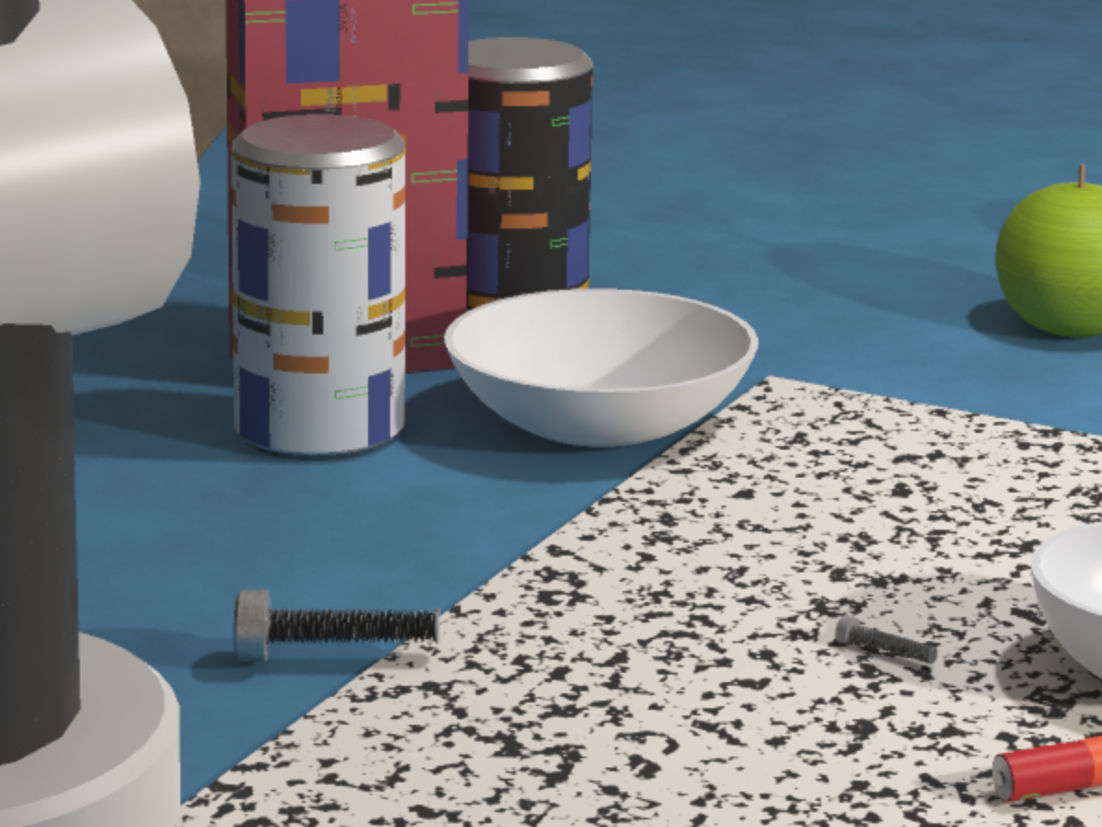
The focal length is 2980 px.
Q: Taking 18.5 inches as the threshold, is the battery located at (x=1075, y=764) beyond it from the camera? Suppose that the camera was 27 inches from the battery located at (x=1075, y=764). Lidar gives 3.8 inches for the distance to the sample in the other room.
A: yes
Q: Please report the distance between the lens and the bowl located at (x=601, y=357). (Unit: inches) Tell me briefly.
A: It's 37.2 inches away.
